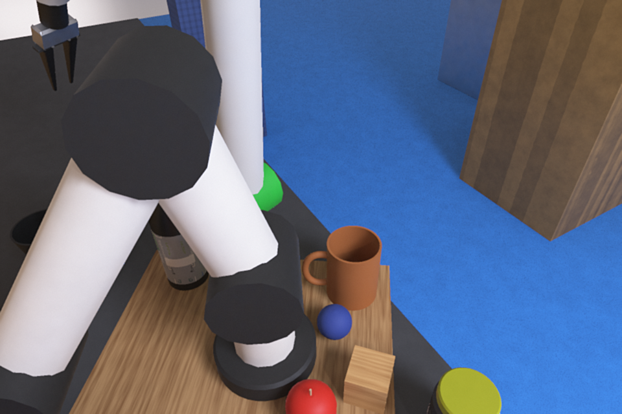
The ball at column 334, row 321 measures 4.6 cm across.
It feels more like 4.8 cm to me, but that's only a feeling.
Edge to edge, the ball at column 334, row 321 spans 4.6 cm.
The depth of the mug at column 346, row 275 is 60.8 cm.
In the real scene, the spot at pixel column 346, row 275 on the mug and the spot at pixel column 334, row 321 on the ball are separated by 6.4 cm, point to point.
